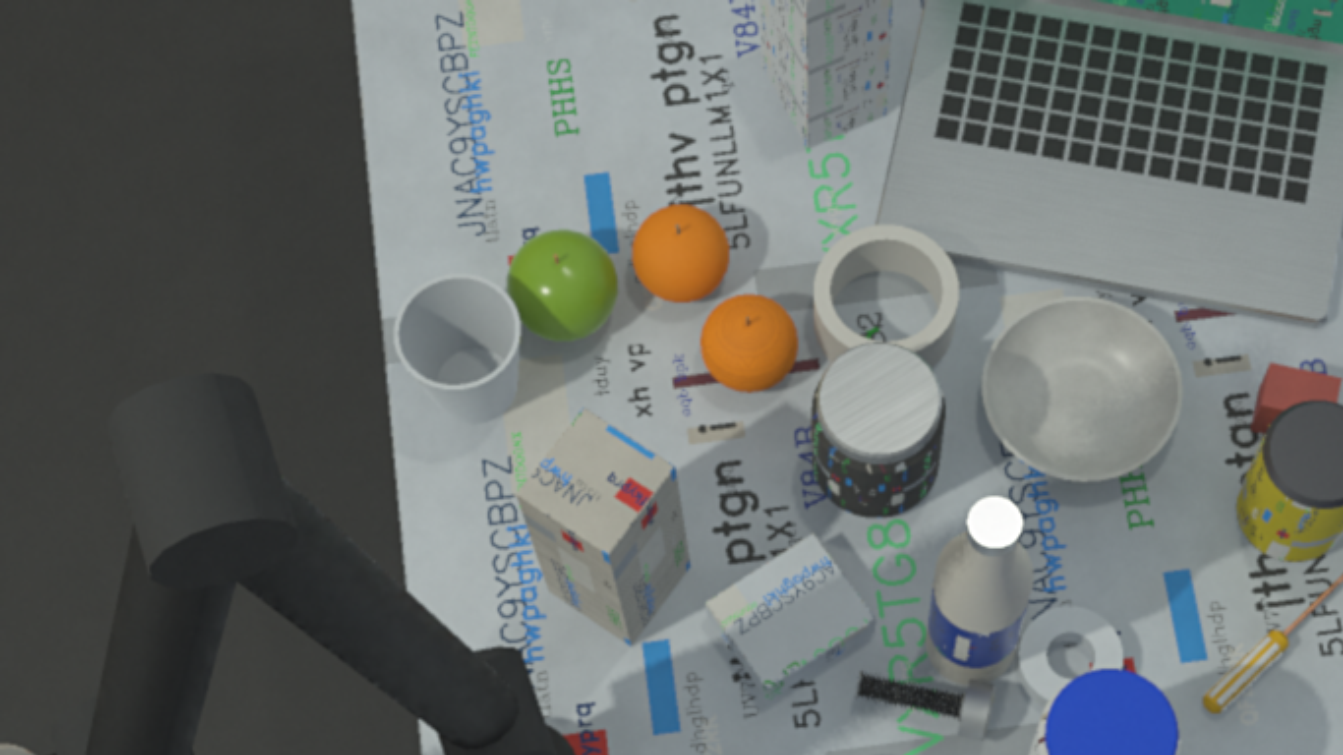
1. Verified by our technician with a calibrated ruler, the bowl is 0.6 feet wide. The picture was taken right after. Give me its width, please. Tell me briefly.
0.6 feet wide.
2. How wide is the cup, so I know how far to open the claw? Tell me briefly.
0.4 feet wide.
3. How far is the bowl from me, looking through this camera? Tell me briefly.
7.5 feet from the camera.
